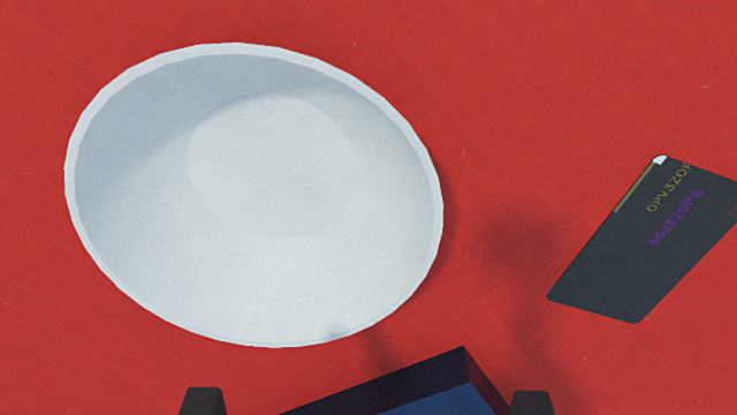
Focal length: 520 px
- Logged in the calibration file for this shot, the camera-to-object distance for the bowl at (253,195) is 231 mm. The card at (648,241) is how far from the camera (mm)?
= 251
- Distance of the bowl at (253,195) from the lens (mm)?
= 231
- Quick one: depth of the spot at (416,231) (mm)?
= 208
